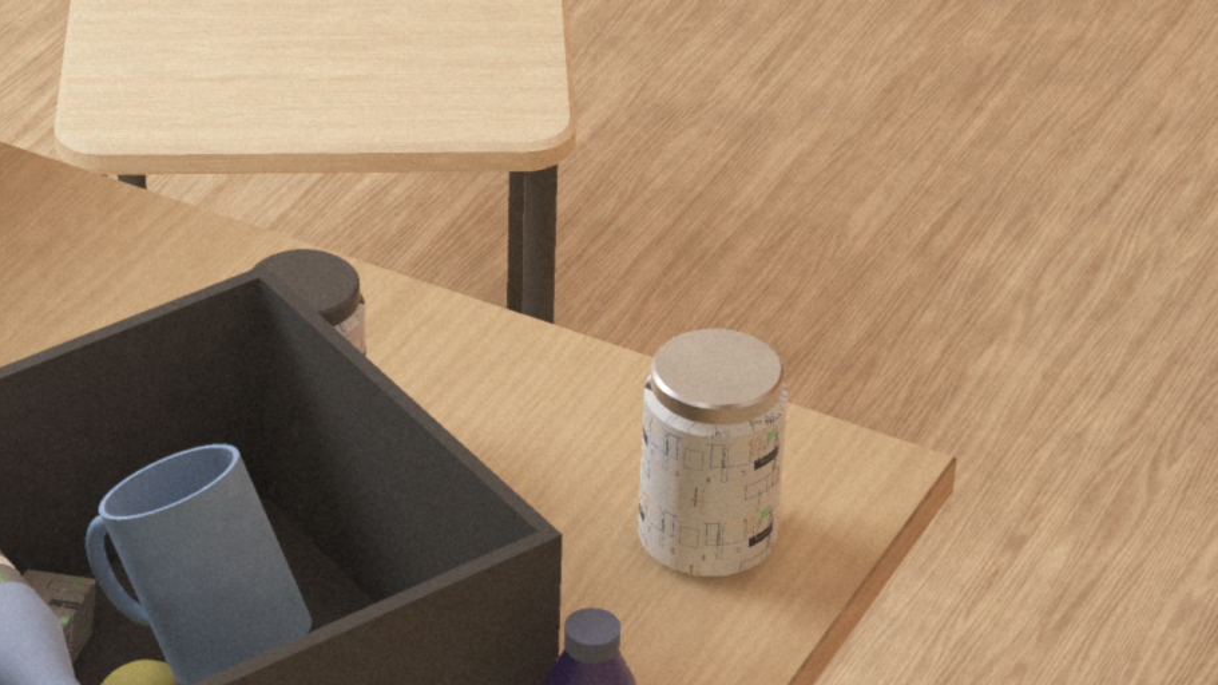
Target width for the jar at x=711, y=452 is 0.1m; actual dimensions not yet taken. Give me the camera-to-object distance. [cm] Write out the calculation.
True span ≈ 8.2 cm
Endpoints: (642, 449), (783, 456)
Span in the image = √((783 − 642)² + (456 − 449)²) = 141 px
Focal length ≈ 3600 px
Depth = focal length × true span / span in the image = 3600 × 8.2 / 141 = 209.4 cm
